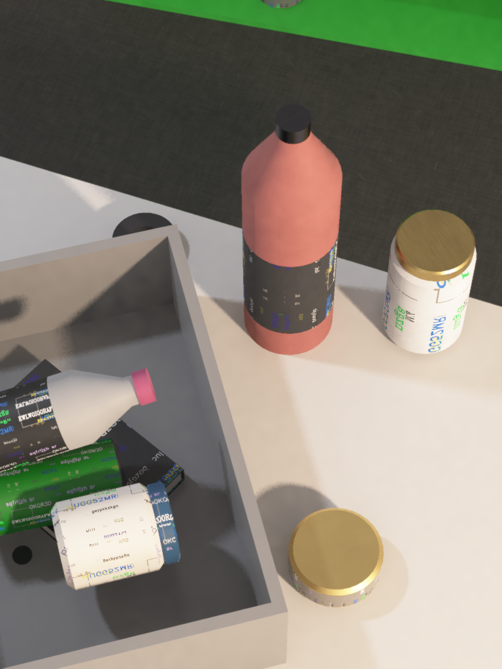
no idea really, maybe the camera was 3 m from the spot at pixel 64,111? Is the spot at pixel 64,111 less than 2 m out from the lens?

Nope.

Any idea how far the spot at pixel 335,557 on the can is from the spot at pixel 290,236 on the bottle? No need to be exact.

Roughly 0.3 m.

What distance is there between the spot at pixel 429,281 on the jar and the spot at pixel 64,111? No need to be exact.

Roughly 1.5 m.

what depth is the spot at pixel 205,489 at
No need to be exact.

Roughly 1.5 m.

